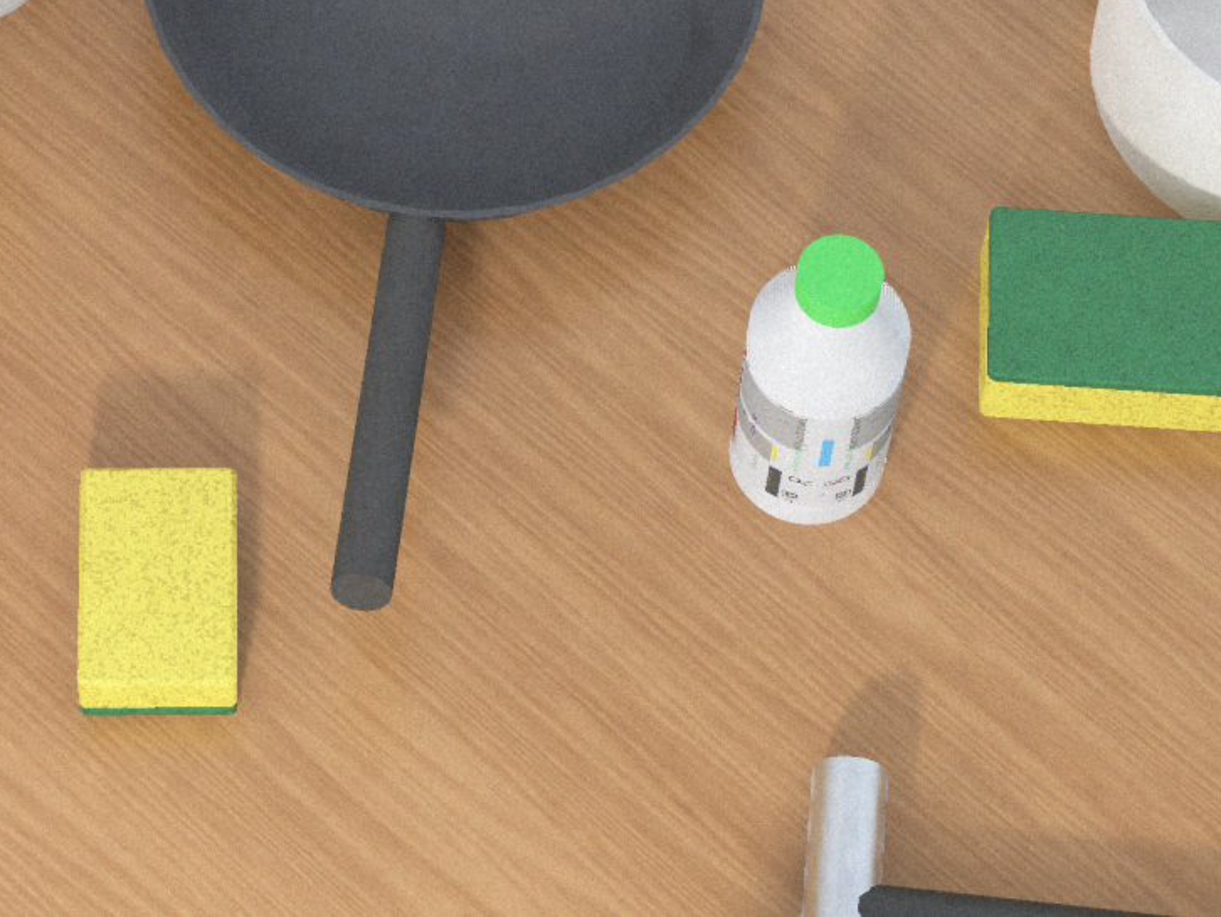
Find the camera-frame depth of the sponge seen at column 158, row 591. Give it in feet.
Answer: 6.2
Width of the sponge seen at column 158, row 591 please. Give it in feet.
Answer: 0.2
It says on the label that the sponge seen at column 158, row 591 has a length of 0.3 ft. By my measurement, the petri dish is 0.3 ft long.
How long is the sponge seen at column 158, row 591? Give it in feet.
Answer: 0.3
